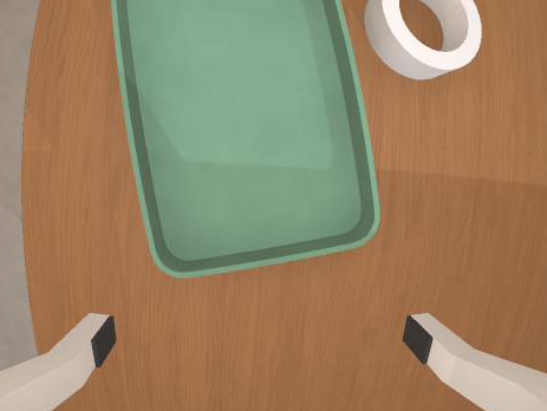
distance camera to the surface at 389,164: 0.327 m.
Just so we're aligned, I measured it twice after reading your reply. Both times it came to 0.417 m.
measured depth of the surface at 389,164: 0.417 m.
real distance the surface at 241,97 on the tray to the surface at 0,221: 1.285 m.
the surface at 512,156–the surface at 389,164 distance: 0.212 m.
